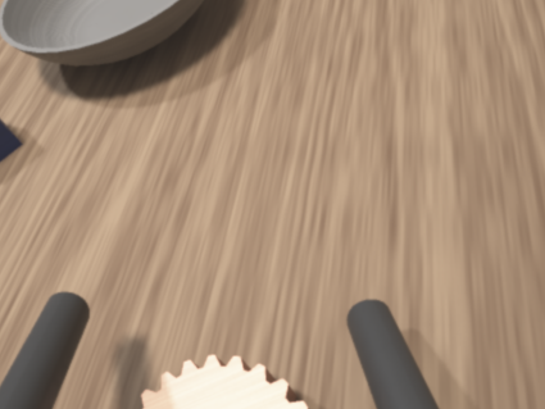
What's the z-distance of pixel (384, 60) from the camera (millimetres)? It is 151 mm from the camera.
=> The stated value is 151 mm.
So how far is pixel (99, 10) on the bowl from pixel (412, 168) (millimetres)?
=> 170 mm
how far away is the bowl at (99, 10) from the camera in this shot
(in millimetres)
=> The depth is 204 mm.
